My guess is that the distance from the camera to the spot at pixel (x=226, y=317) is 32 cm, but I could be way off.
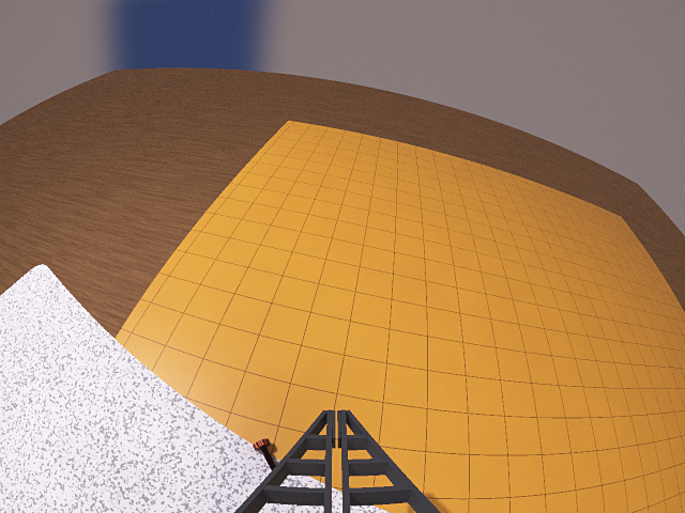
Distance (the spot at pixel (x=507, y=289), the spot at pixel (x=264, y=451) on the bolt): 31 cm.
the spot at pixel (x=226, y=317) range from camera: 27 cm.
